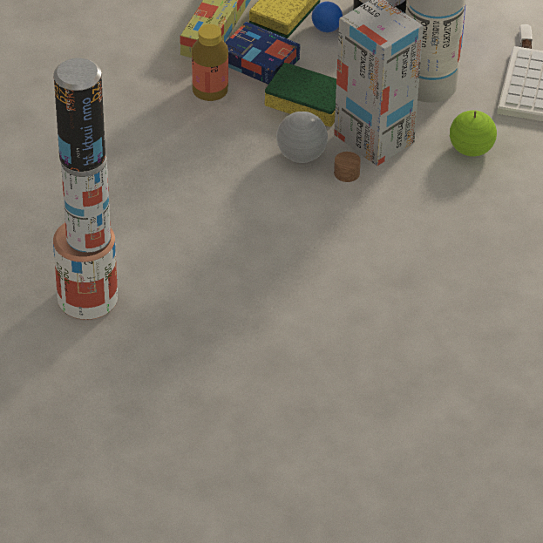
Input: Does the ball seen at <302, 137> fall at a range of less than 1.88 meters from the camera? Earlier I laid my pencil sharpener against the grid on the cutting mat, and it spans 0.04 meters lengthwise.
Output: nope
